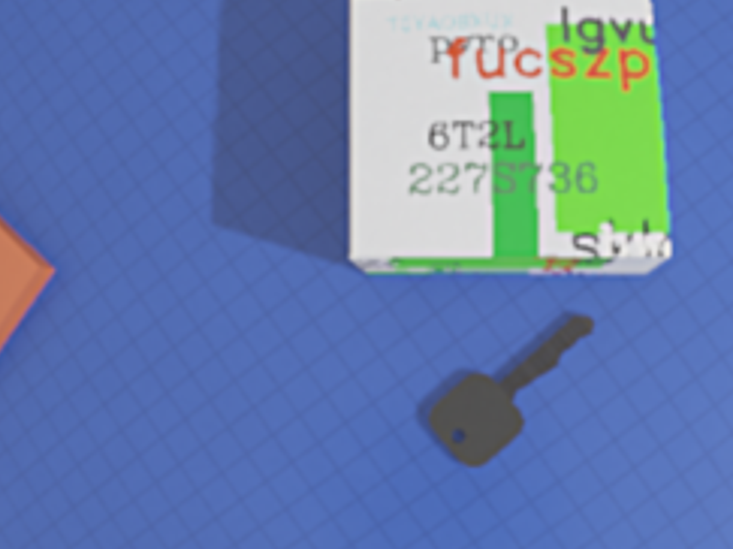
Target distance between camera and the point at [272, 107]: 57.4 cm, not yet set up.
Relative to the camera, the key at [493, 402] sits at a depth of 22.3 cm.
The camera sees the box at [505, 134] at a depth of 20.1 cm.
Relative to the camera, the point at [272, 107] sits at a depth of 24.8 cm.
